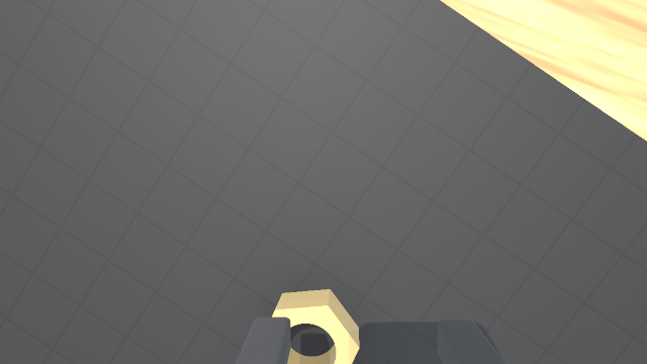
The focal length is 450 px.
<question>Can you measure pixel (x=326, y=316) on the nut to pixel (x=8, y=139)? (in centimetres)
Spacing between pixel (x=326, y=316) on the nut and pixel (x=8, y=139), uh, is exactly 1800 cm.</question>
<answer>About 17 cm, going by the photo. Is 1800 cm a typo?</answer>
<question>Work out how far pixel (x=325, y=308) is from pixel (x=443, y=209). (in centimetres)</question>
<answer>7 cm</answer>
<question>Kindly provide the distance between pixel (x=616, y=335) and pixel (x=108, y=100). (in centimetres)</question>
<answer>25 cm</answer>
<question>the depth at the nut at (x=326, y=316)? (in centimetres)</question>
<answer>19 cm</answer>
